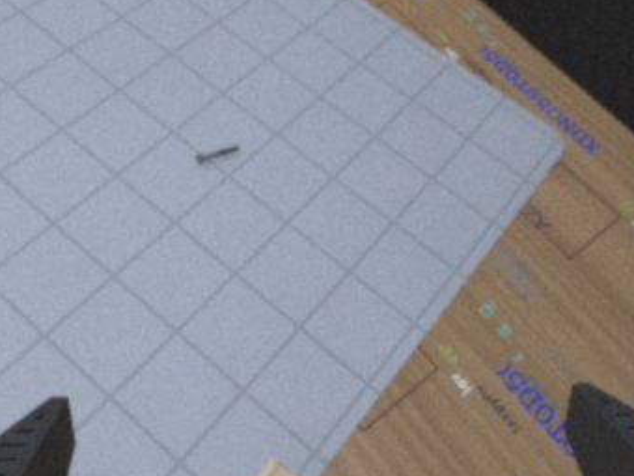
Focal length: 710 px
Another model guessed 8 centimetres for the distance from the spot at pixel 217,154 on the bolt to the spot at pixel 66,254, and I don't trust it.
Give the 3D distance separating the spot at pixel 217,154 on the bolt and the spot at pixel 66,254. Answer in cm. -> About 10 centimetres
